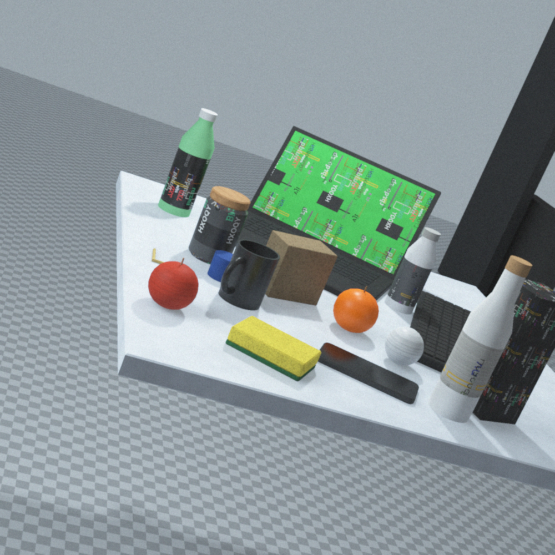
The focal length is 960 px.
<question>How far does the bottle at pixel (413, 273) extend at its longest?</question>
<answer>0.15 m</answer>
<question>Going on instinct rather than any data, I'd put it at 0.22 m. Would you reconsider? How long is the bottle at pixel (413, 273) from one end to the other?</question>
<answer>0.15 m</answer>
